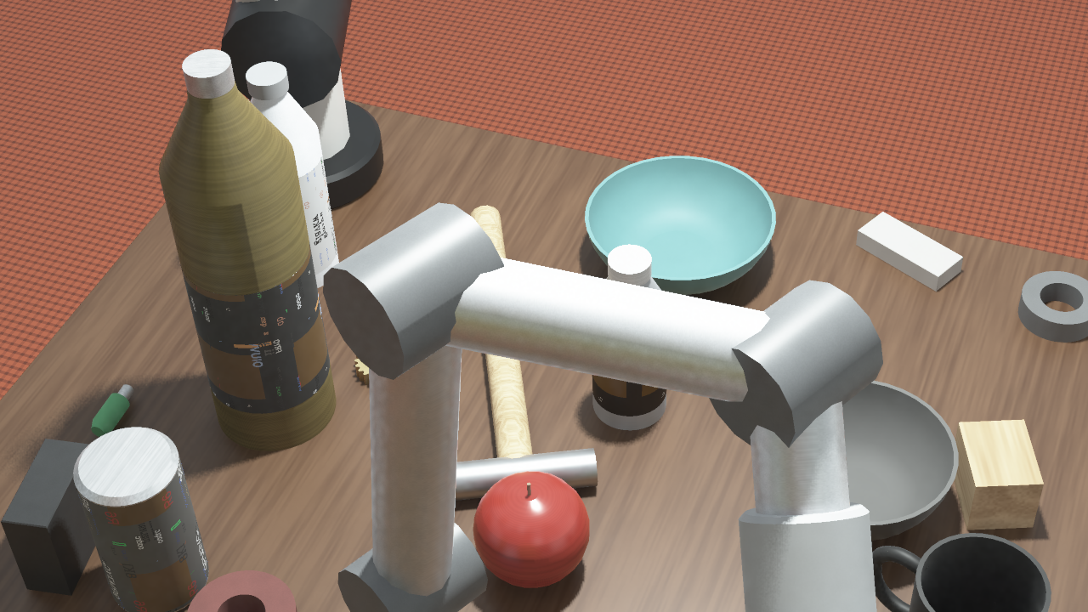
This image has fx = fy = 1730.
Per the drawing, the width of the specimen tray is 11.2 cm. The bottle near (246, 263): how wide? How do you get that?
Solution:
Depth ≈ 115.4 cm
Opposite edges: (180, 263), (308, 235)
Span in the image = √((308 − 180)² + (263 − 235)²) = 131 px
Real span = depth × span in the image / focal length = 115.4 × 131 / 1730 = 8.7 cm
